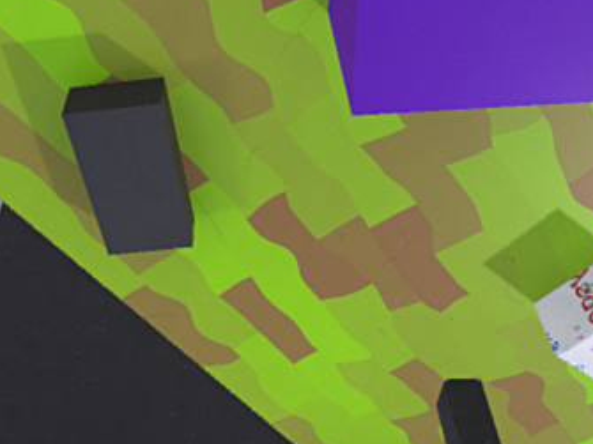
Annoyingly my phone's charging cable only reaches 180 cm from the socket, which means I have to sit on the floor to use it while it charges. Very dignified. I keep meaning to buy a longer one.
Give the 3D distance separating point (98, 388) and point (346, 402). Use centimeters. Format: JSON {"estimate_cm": 138.6}
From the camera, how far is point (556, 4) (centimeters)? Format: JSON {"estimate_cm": 17.8}
